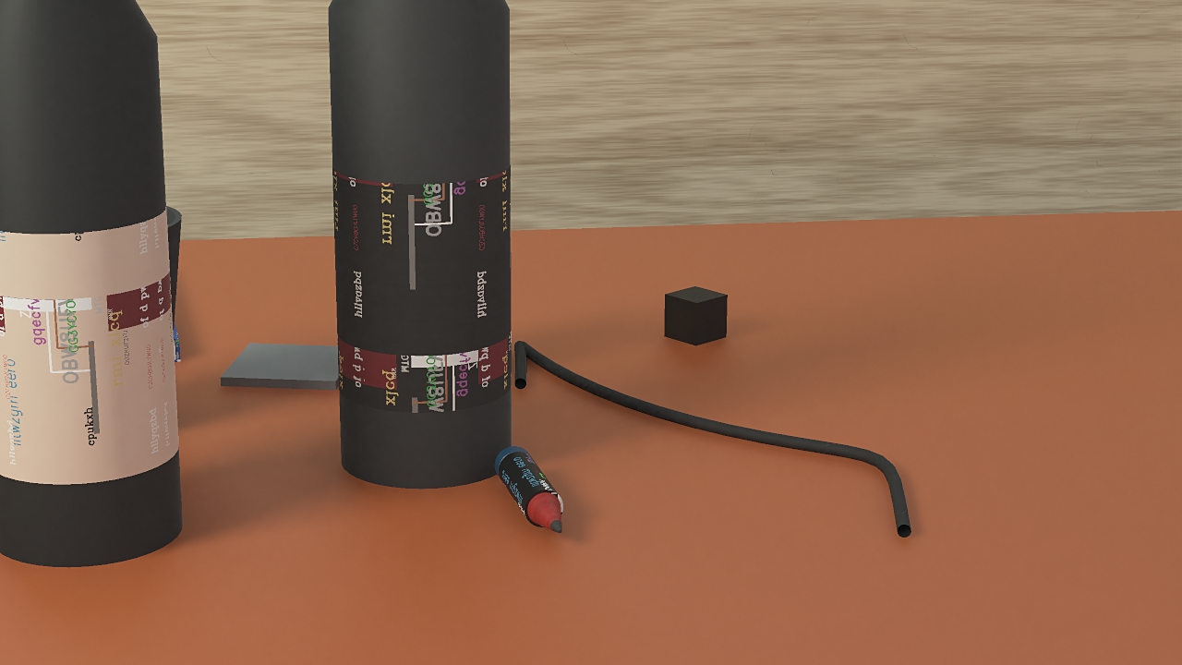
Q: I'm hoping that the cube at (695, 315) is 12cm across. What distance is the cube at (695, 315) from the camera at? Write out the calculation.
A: Physical span ≈ 3.7 cm
Endpoints: (665, 314), (726, 316)
Apparent span = √((726 − 665)² + (316 − 314)²) = 61 px
Focal length ≈ 2130 px
Distance from the camera = focal length × physical span / apparent span = 2130 × 3.7 / 61 = 129.2 cm
